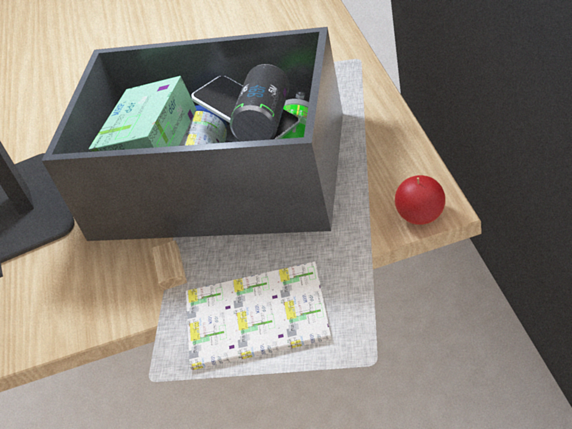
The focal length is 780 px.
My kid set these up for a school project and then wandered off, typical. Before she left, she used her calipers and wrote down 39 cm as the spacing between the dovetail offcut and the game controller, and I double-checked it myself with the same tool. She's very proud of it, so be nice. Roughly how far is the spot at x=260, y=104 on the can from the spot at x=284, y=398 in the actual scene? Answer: approx 115 cm
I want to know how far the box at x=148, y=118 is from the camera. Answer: 112 cm.
